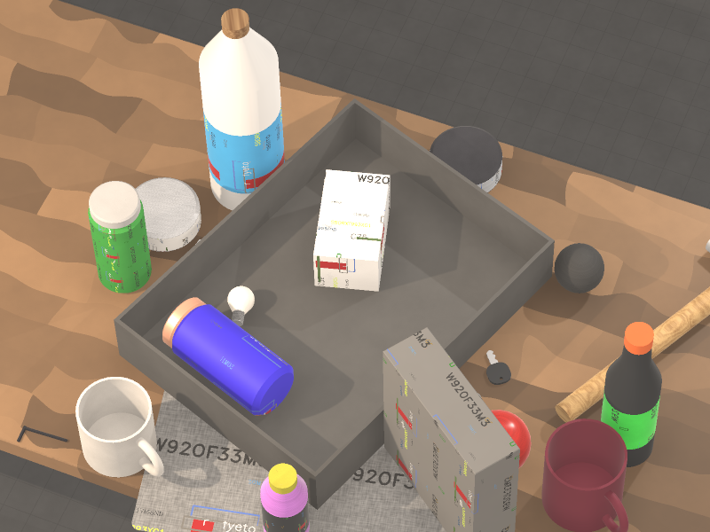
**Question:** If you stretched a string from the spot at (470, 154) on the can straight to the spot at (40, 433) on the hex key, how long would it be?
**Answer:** about 0.6 metres

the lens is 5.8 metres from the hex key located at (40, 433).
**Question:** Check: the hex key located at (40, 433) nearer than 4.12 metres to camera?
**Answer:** nope

